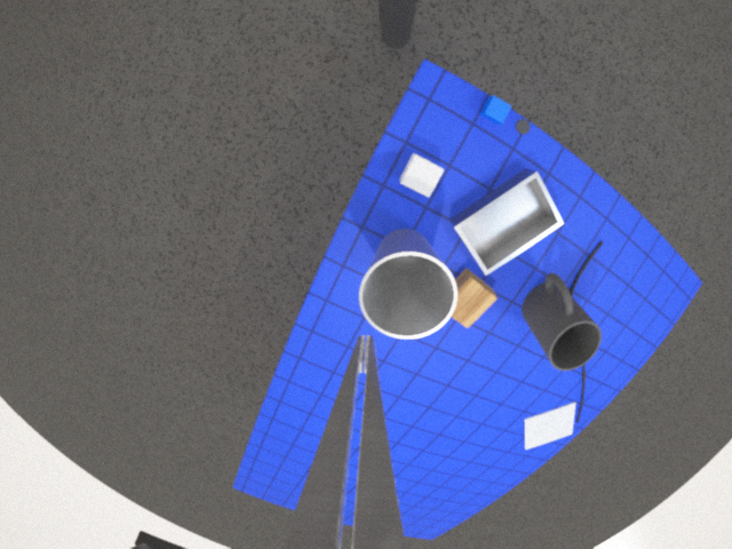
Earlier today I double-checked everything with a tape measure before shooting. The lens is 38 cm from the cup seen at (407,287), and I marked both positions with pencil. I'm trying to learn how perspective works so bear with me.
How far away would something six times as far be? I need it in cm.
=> It works out to 228cm.
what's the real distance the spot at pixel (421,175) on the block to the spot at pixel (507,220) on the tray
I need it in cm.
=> I get 12.3cm.
